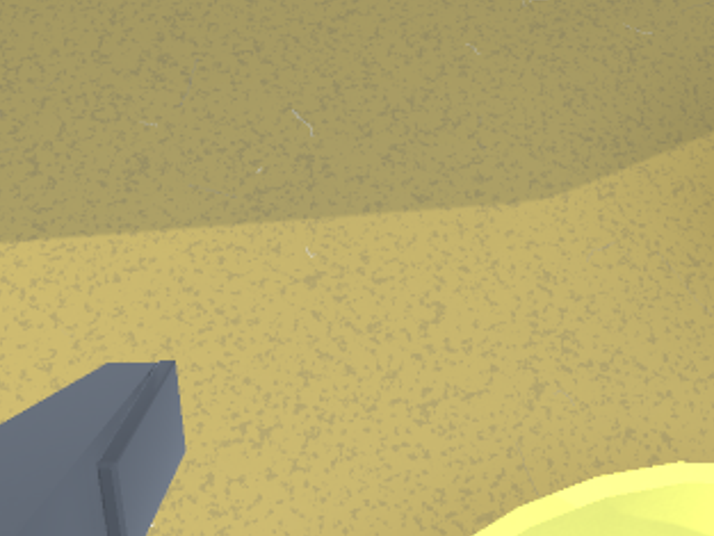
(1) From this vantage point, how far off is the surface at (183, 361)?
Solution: Looks like 187 mm.
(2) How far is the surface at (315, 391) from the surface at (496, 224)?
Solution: ~54 mm
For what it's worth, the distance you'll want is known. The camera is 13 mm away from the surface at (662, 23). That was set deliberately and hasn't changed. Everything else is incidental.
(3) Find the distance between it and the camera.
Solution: Roughly 242 mm. The 13 mm figure must have the wrong number or unit.
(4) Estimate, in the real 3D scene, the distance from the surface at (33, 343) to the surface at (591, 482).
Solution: roughly 106 mm
